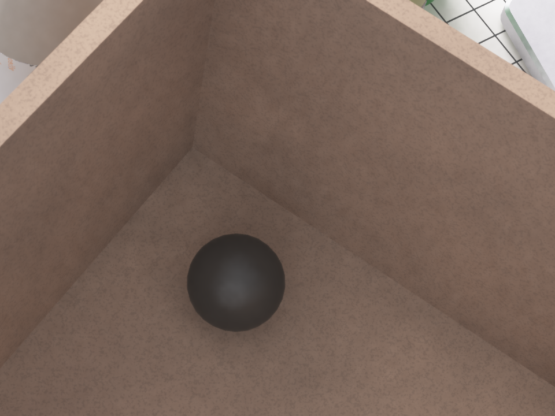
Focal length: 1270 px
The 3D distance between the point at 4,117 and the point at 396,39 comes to 14.3 centimetres.
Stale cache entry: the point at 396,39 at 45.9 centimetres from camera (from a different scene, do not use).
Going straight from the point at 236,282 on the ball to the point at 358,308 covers 7.3 centimetres.
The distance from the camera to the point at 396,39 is 46.1 centimetres.
